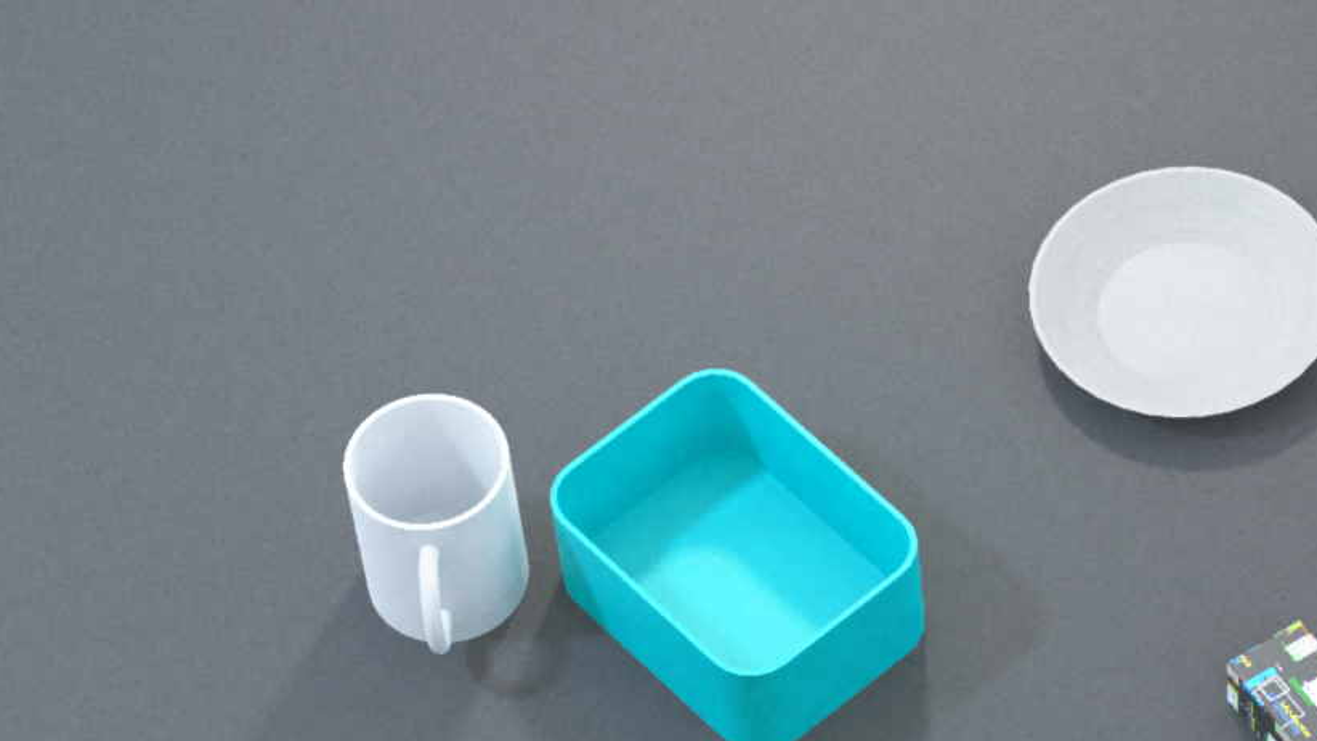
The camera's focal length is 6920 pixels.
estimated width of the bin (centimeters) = 20
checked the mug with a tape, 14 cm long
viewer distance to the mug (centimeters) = 394
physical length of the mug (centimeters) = 14
